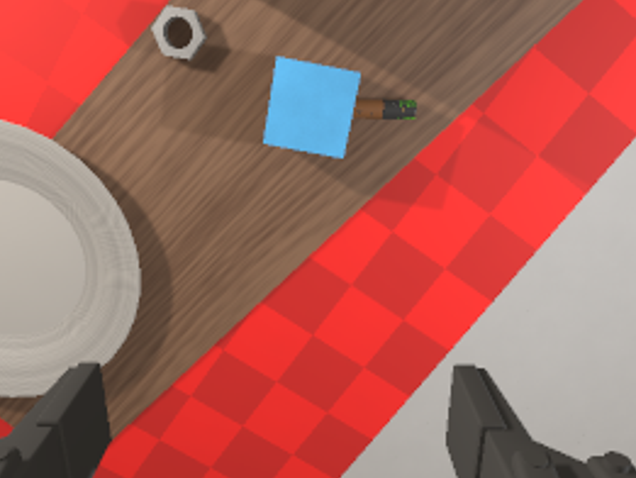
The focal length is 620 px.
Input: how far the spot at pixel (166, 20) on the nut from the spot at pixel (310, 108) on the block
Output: about 0.121 m
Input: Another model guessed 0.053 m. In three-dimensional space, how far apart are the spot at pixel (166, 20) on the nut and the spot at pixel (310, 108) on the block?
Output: about 0.121 m
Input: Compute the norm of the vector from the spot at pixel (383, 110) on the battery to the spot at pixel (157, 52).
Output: about 0.173 m
